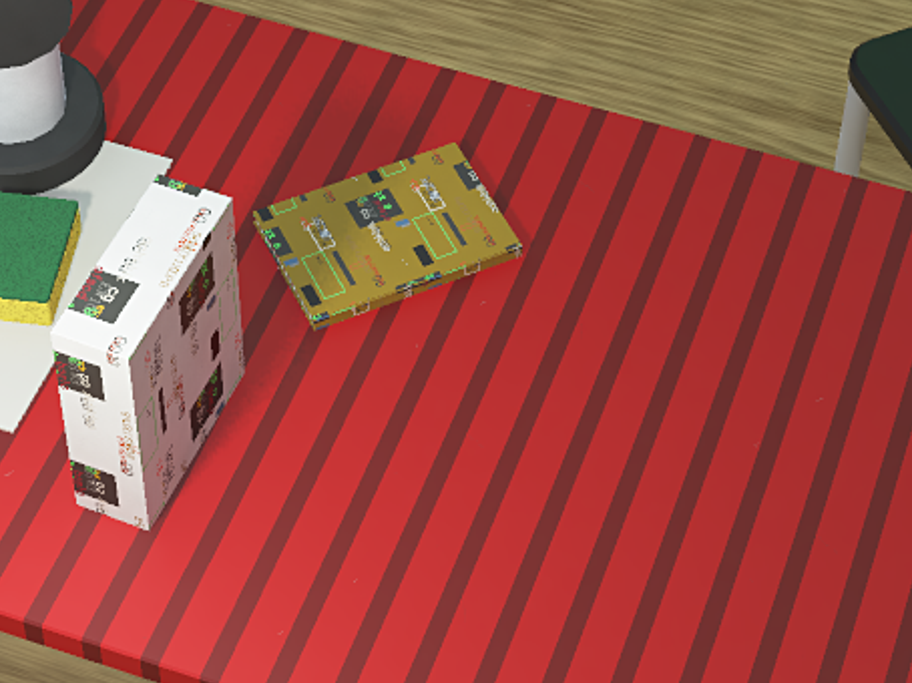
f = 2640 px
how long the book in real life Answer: 0.18 m
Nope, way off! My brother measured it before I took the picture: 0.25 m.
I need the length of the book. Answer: 0.25 m
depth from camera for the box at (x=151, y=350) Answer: 2.5 m
